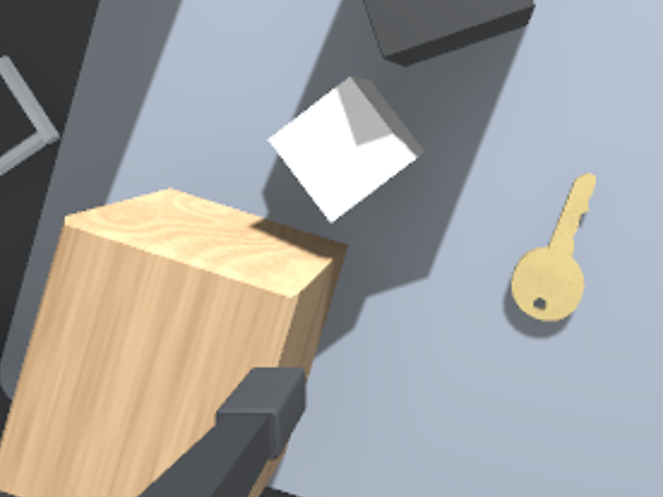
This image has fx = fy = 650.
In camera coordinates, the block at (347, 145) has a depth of 16.9 cm.
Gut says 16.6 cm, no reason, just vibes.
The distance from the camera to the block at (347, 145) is 16.9 cm.
